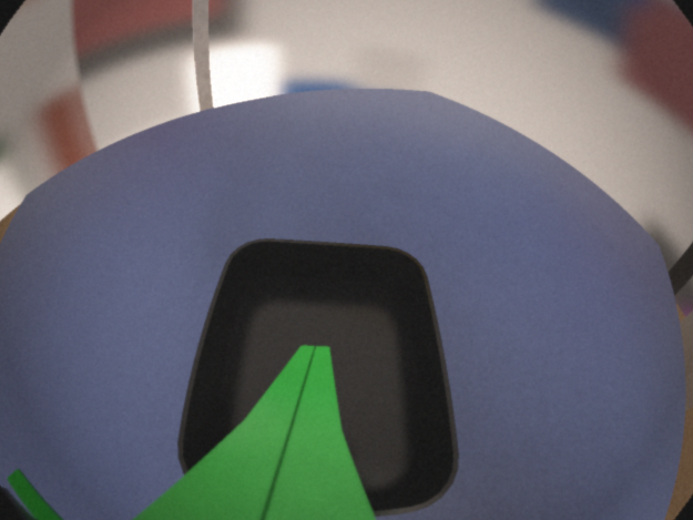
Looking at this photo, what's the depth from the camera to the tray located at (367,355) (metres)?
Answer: about 0.153 m
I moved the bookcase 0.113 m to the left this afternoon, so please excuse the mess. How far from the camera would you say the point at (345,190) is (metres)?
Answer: about 0.279 m
